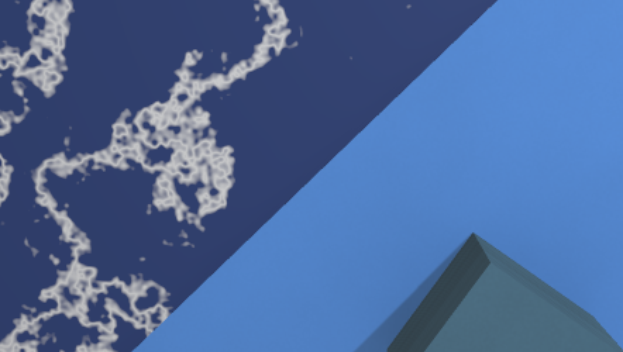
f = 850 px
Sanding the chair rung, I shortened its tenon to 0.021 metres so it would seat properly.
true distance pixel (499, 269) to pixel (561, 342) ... 0.019 metres.
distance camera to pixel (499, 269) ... 0.16 metres.
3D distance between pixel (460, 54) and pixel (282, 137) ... 0.045 metres.
